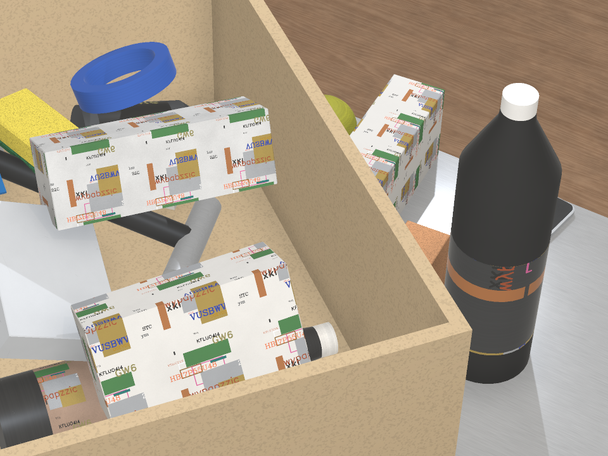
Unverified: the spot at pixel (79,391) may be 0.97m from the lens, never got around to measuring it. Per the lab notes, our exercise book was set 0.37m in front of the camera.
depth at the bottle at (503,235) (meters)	1.33
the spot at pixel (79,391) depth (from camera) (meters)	1.33
